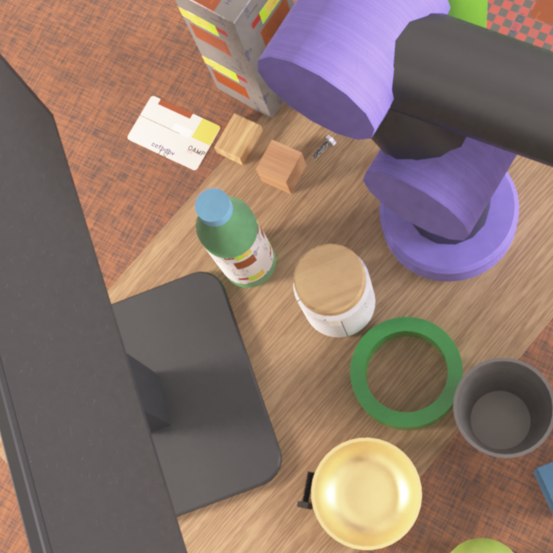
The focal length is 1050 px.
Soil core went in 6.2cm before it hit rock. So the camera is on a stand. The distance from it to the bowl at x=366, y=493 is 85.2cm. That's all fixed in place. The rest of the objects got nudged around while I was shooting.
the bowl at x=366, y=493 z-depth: 85.2cm
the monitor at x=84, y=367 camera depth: 65.3cm
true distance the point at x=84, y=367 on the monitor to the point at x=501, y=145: 29.7cm
